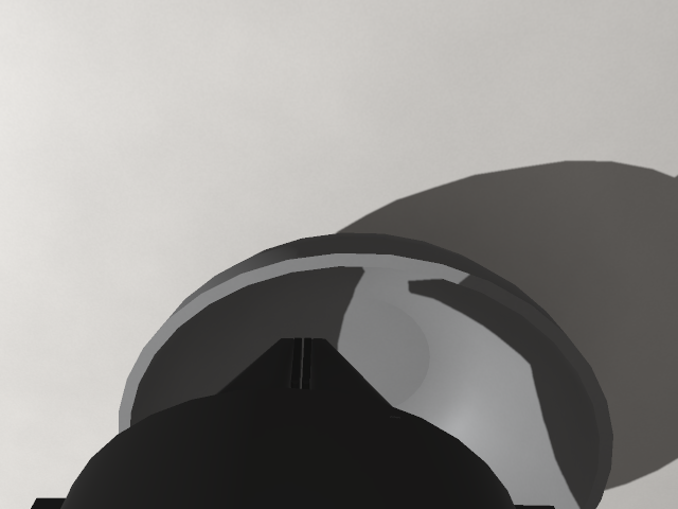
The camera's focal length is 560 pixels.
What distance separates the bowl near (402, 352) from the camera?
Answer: Approx. 18 centimeters
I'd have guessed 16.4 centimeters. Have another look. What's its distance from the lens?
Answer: Approx. 18 centimeters
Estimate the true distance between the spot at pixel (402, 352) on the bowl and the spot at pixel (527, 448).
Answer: Approx. 4.5 centimeters
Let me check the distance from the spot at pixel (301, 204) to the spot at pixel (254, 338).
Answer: Approx. 4.7 centimeters
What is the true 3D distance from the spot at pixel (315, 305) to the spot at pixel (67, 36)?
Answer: Approx. 10.2 centimeters
